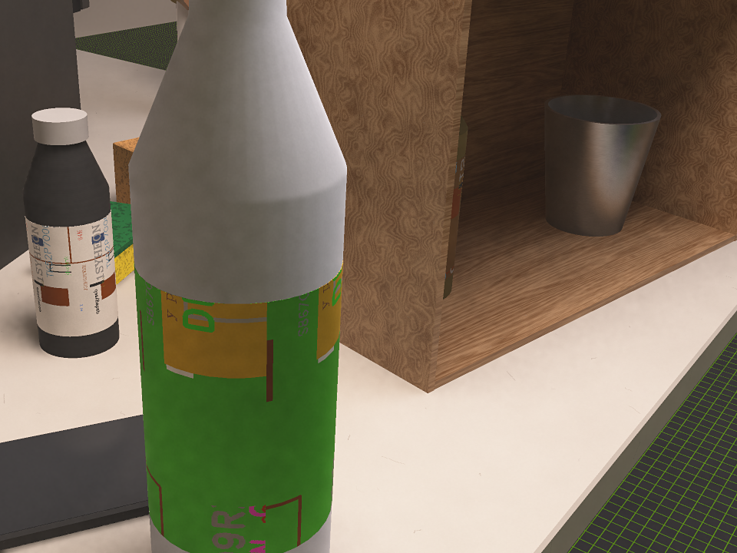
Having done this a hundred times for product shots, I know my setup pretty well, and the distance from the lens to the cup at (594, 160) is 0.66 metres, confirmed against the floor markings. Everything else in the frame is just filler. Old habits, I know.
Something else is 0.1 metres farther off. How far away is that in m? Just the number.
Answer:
0.76
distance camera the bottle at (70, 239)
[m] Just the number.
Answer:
0.476
